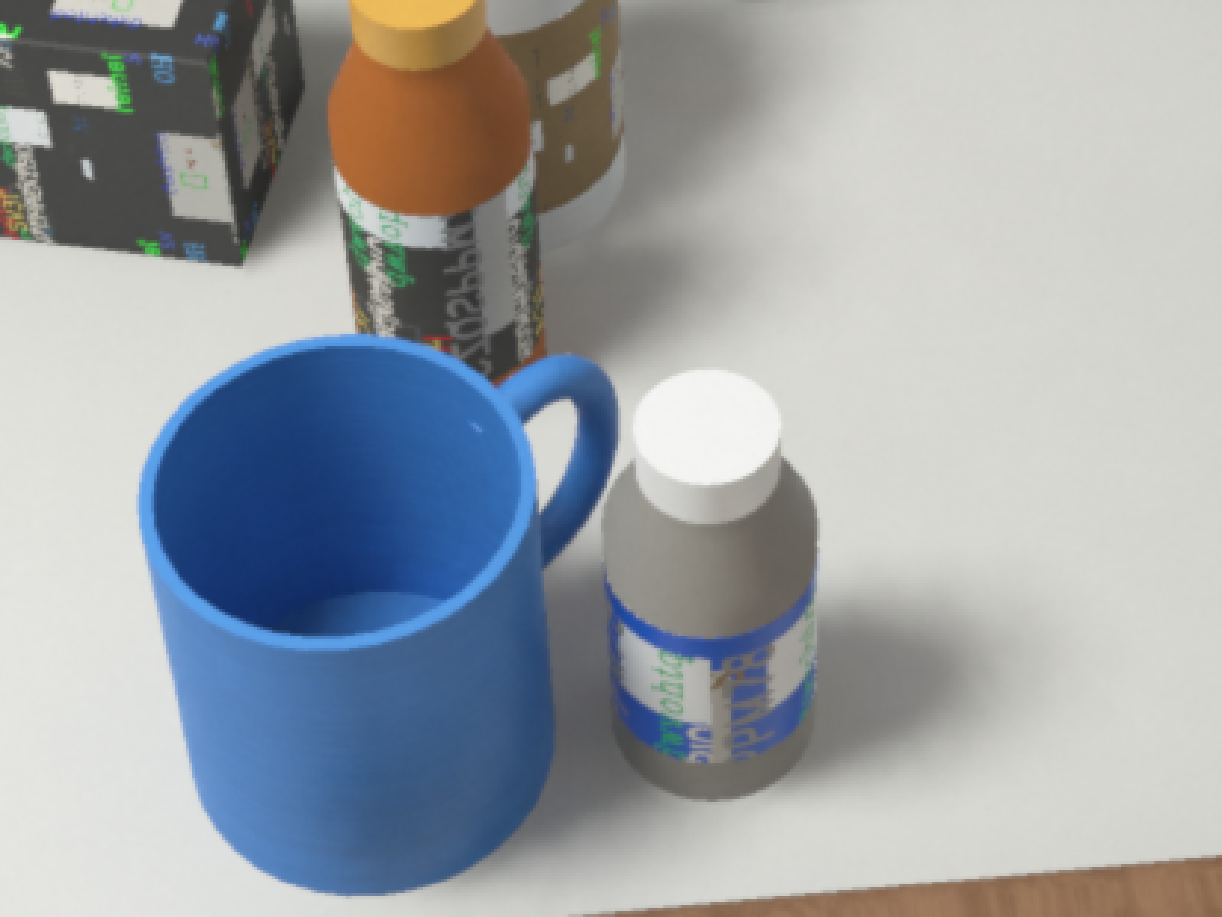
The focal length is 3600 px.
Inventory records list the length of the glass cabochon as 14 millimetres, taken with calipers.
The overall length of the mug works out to 122 millimetres.
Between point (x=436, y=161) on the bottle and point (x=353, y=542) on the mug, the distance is 90 millimetres.
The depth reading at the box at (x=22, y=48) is 857 millimetres.
